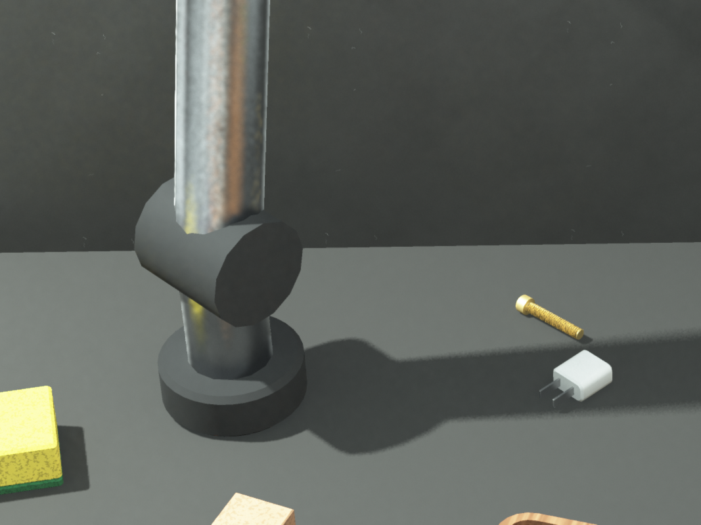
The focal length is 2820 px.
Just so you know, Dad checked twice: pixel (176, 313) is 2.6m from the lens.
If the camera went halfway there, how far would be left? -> 1.3m
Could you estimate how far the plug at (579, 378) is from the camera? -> 2.46m
